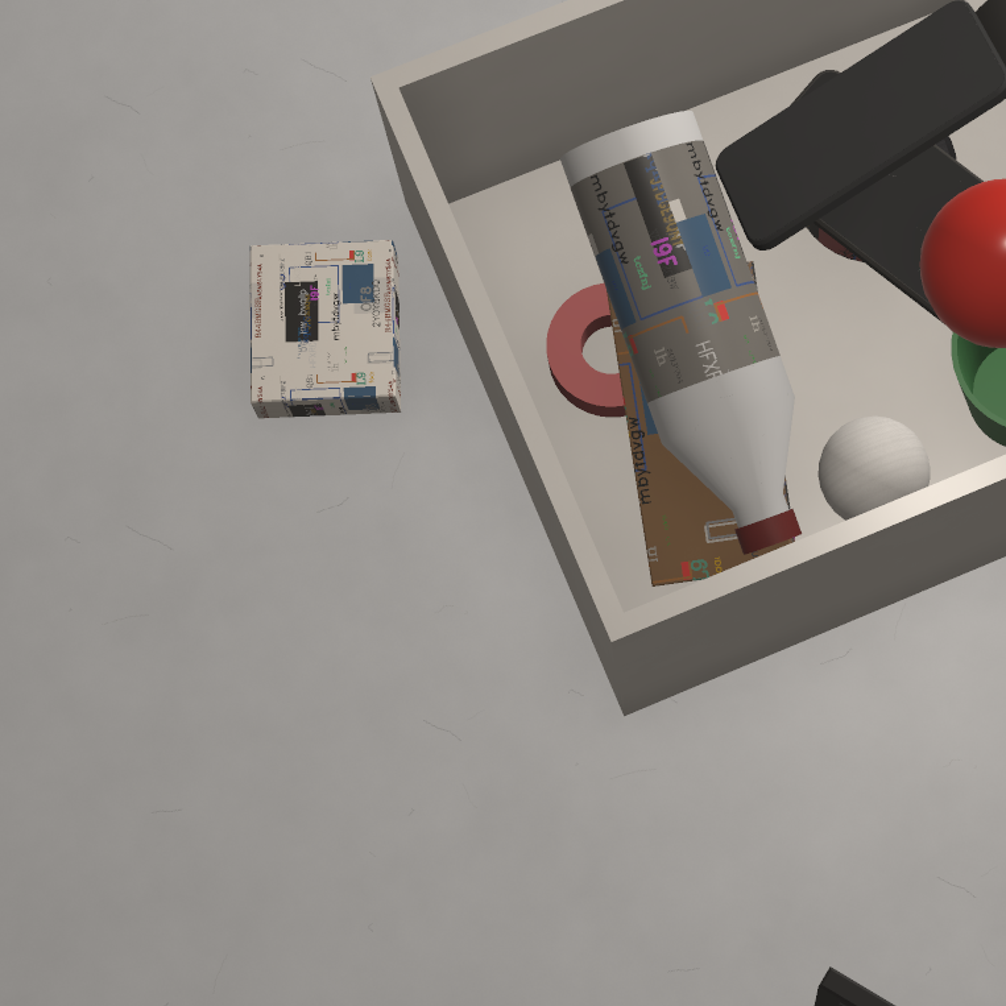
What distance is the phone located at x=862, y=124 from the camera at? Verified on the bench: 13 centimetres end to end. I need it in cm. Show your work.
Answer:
Actual size = 13.0 cm (as stated)
Opposite edges: (733, 207), (991, 42)
Apparent size = √((991 − 733)² + (207 − 42)²) = 306 px
Focal length ≈ 3190 px
Distance from the camera = focal length × actual size / apparent size = 3190 × 13.0 / 306 = 135.5 cm
